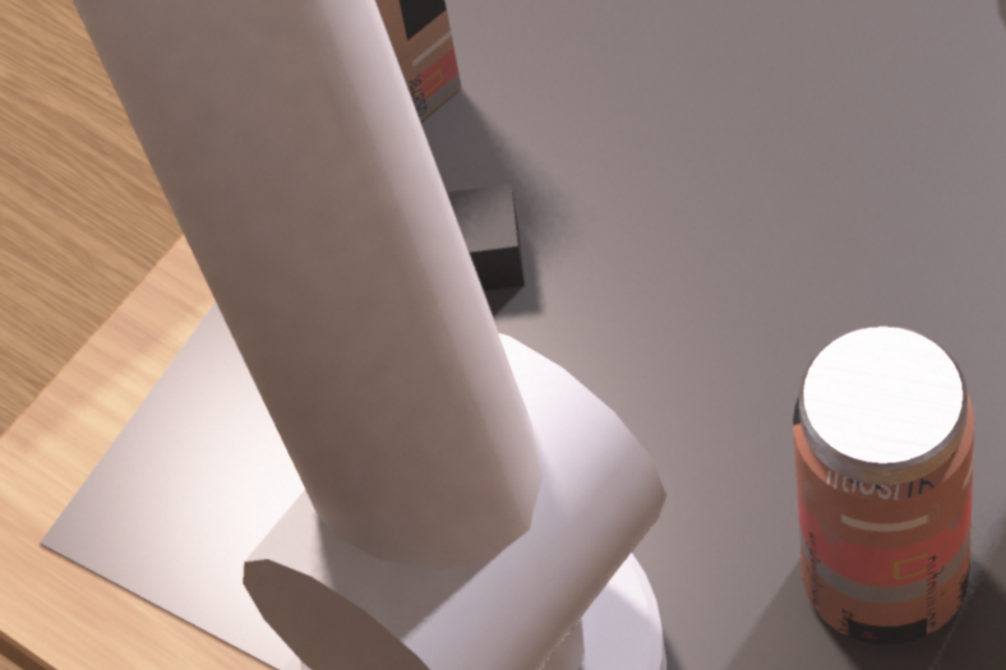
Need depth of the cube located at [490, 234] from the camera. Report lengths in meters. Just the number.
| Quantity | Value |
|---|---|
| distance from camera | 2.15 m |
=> 2.15
